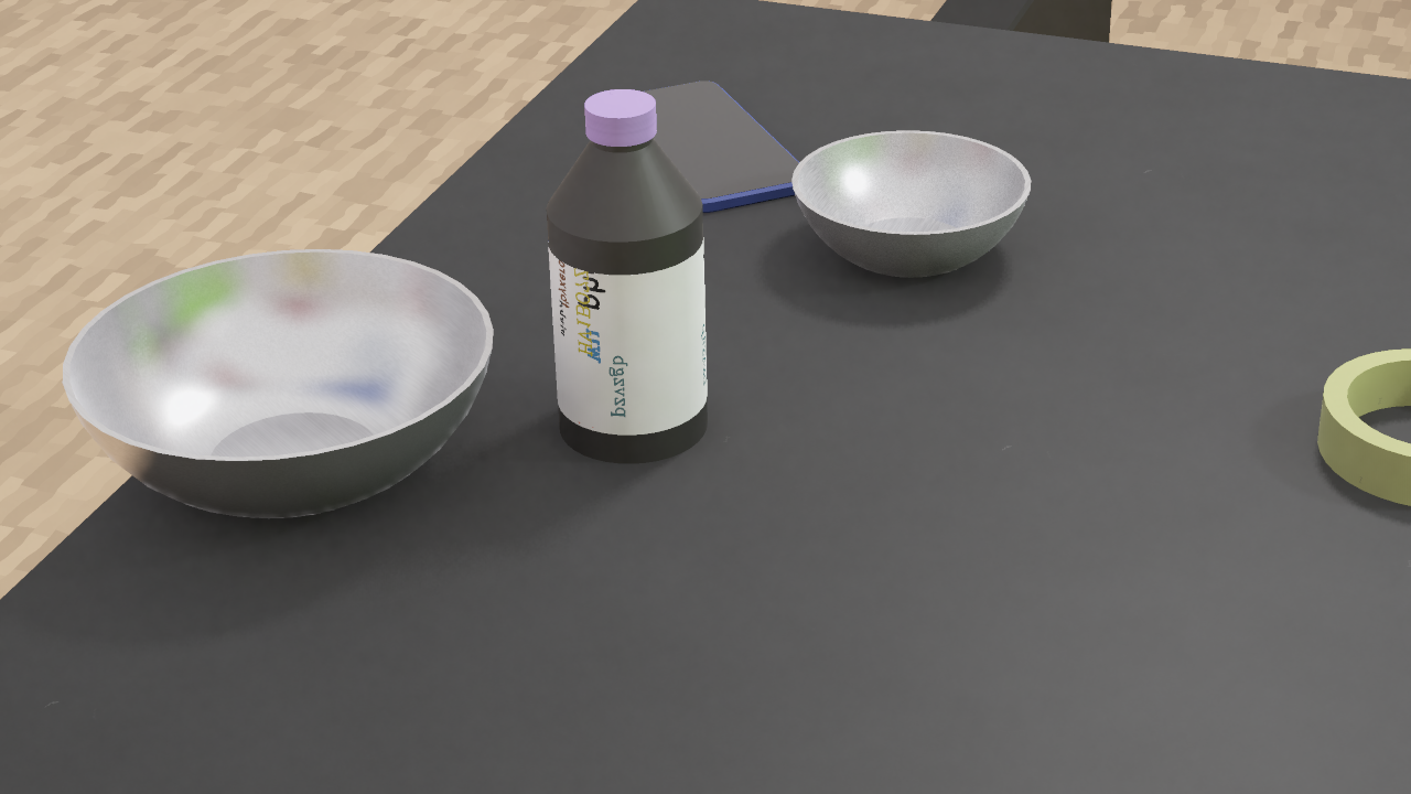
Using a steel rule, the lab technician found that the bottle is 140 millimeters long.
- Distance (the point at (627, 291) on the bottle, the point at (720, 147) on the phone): 274 millimeters
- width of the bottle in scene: 56 millimeters
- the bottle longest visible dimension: 140 millimeters
